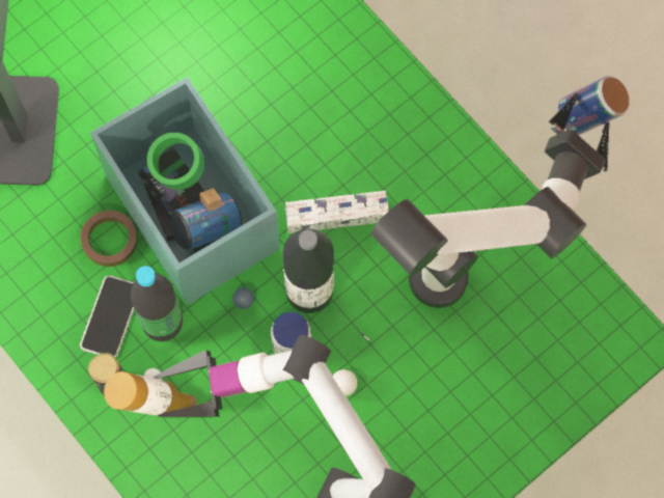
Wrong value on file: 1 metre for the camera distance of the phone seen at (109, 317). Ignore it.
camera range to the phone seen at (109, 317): 3 metres
